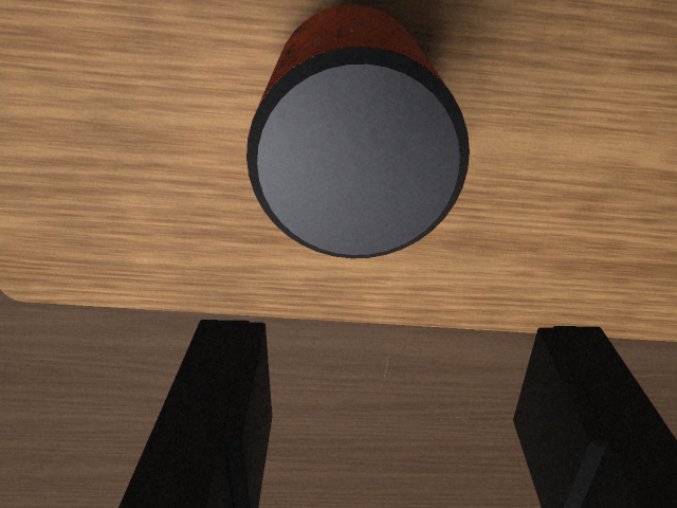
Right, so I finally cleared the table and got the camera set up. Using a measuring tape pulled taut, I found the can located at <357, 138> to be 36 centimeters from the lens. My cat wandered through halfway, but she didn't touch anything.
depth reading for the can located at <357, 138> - 36 centimeters.
